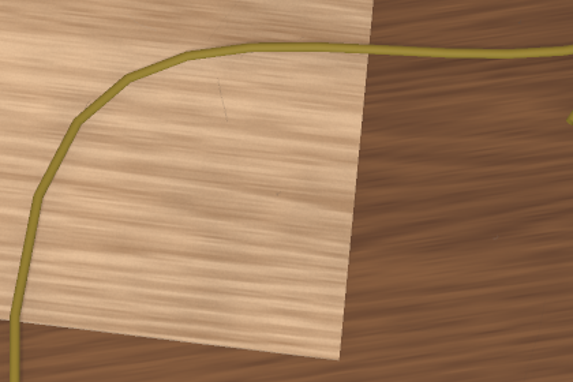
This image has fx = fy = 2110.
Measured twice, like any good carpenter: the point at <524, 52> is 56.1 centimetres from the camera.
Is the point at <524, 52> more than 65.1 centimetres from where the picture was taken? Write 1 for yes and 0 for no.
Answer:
0
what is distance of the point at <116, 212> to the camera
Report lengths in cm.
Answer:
Roughly 53.8 centimetres.
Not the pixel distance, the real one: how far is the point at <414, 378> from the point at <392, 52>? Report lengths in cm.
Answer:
Roughly 9 centimetres.
